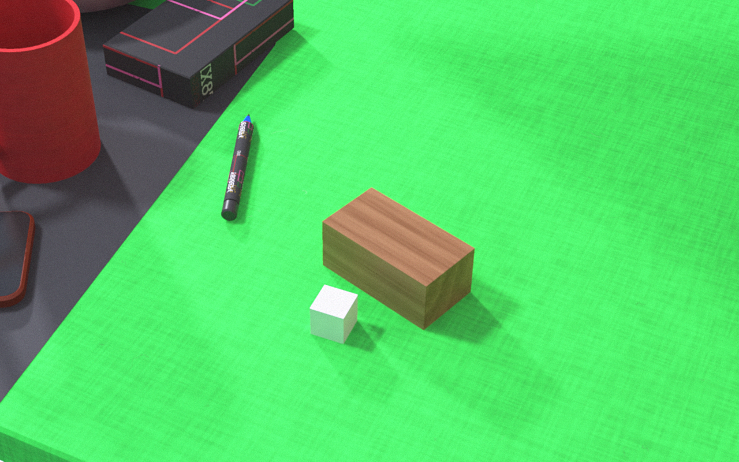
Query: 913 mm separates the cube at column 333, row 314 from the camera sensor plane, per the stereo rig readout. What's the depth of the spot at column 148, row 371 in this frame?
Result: 905 mm
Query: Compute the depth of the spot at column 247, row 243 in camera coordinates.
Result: 1009 mm
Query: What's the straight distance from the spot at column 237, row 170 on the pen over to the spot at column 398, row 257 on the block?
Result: 196 mm
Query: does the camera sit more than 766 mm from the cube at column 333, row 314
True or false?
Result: True
